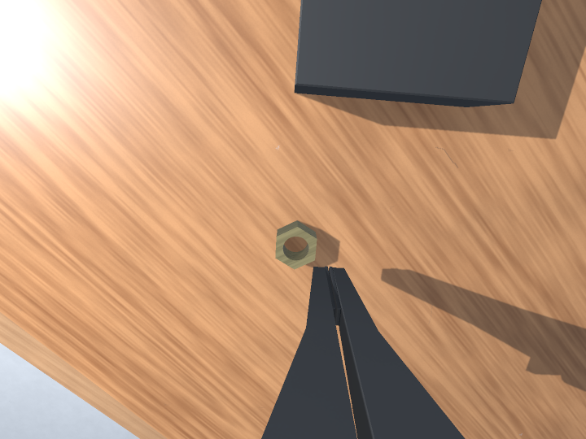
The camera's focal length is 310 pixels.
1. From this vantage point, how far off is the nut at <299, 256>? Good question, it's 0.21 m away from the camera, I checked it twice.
0.21 m
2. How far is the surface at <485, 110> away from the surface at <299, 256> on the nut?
about 0.147 m
